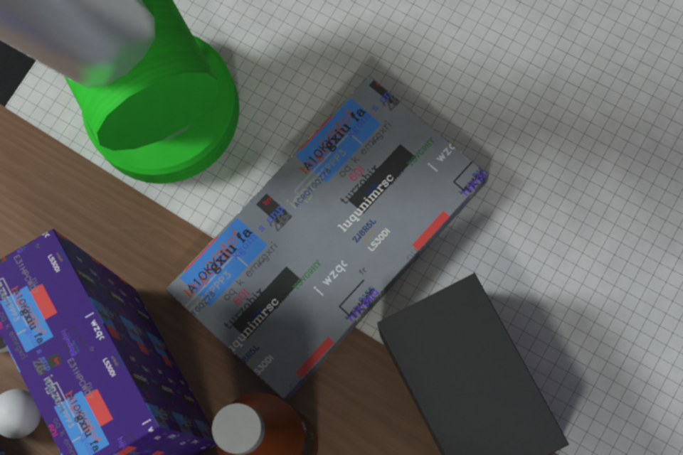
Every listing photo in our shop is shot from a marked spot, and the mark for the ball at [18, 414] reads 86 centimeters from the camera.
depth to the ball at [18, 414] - 86 centimeters
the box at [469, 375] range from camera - 81 centimeters
